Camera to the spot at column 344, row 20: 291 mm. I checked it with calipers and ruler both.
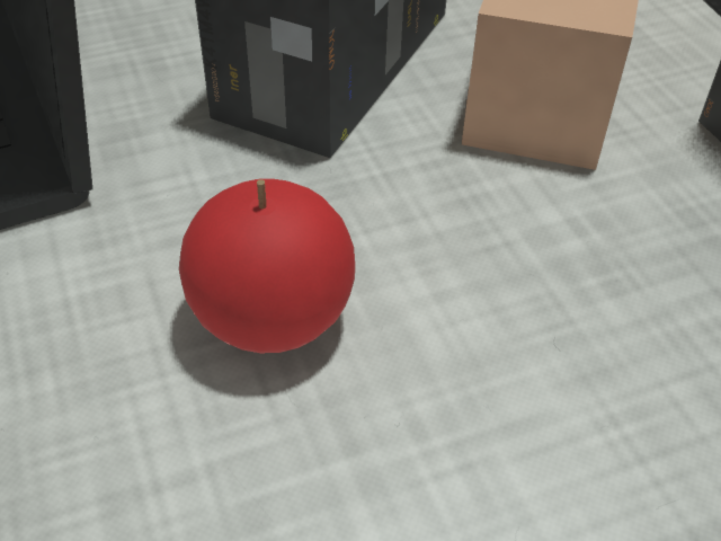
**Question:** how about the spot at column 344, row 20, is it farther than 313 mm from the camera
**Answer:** no

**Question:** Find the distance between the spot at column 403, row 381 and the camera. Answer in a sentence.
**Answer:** The spot at column 403, row 381 is at a depth of 257 mm.

